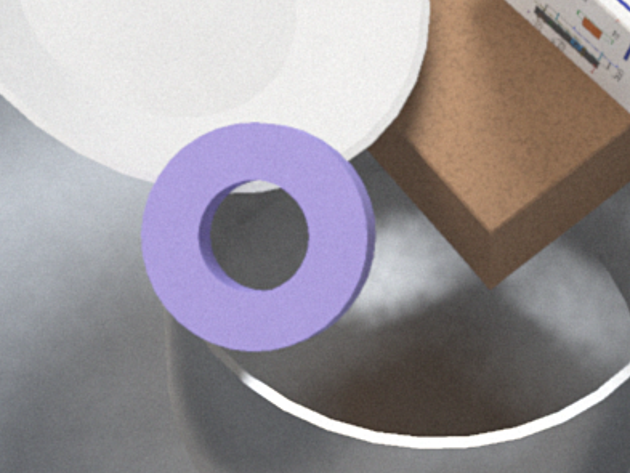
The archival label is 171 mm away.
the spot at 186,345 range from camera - 1006 mm
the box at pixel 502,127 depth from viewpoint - 987 mm
